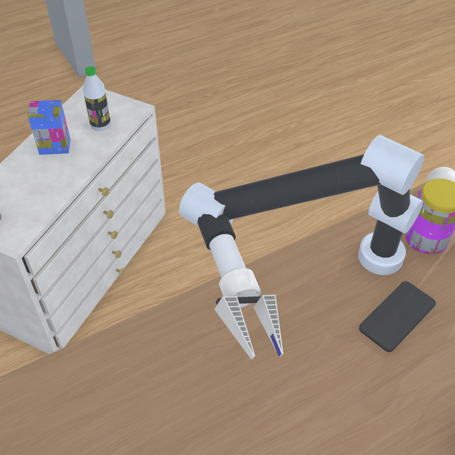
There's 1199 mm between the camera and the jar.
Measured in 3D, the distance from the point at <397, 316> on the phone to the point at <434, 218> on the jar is 200 mm.
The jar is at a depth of 1199 mm.
